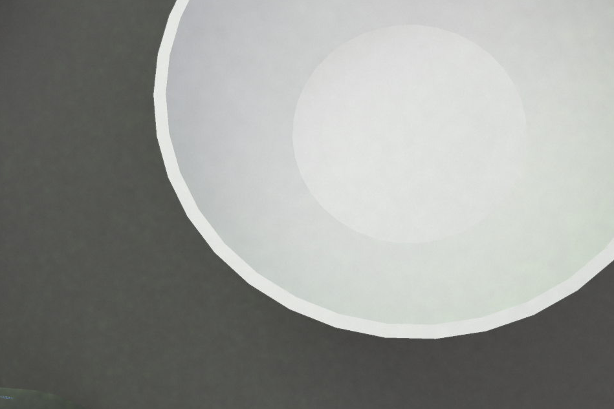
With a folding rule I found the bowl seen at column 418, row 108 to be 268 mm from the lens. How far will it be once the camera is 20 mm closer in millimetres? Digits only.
248
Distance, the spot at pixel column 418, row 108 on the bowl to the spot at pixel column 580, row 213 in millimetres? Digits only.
68
